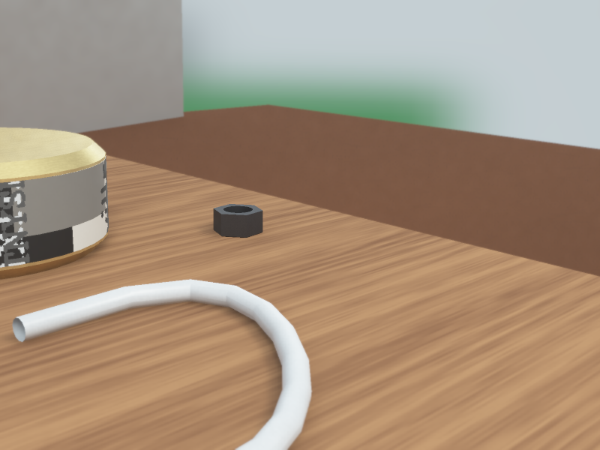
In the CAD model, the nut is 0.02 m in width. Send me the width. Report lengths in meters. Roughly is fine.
0.02 m
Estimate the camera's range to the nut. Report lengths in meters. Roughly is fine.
0.32 m
